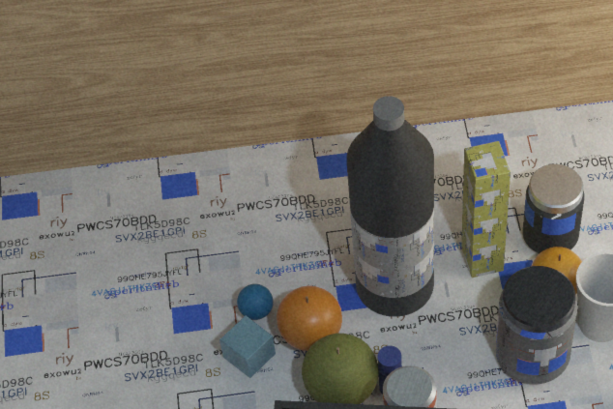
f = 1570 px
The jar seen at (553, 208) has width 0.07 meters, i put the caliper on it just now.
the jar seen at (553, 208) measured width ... 0.07 meters
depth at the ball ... 1.91 meters
